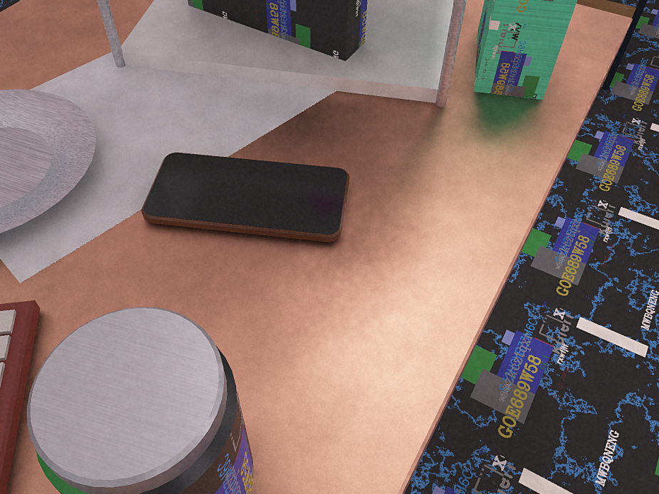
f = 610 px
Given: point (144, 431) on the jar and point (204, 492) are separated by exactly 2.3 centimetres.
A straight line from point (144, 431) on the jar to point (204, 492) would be 2.3 centimetres long.
